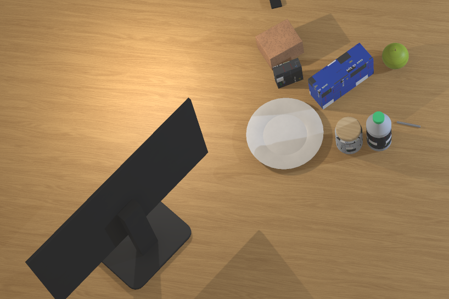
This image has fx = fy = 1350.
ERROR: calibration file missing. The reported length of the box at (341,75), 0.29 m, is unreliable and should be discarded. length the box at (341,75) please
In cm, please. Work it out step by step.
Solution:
Distance from the camera ≈ 358.7 cm
Endpoints: (312, 96), (370, 55)
Span in pixels = √((370 - 312)² + (96 - 55)²) = 71 px
True span = distance from the camera × span in pixels / focal length = 358.7 × 71 / 1350 = 18.9 cm
